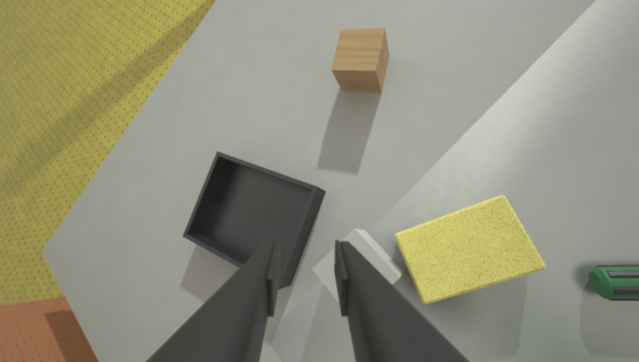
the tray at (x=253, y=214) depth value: 32.5 centimeters
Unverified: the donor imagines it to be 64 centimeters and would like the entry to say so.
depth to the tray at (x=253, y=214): 32.5 centimeters
